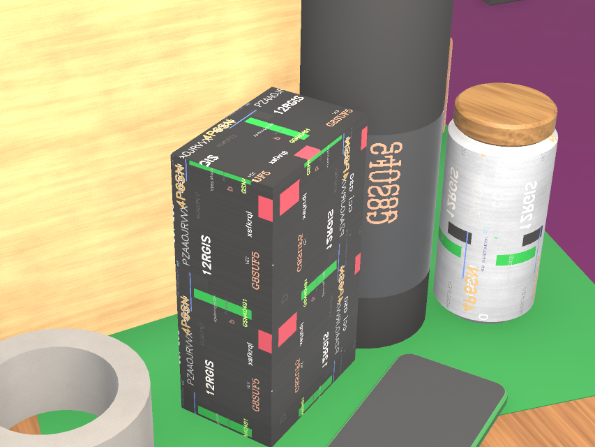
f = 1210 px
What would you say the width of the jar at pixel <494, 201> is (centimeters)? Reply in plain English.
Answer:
The jar at pixel <494, 201> measures 6.6 cm across.
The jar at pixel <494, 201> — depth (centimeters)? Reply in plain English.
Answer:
The distance between the lens and the jar at pixel <494, 201> is 74.6 cm.
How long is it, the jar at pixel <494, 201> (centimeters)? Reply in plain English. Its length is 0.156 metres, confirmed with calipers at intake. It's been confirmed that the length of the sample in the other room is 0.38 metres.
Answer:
The span of the jar at pixel <494, 201> along its longest direction is 15.6 cm.
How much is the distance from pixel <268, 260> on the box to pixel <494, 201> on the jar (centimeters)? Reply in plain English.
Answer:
Measured point to point, pixel <268, 260> on the box and pixel <494, 201> on the jar are 18.4 cm apart.
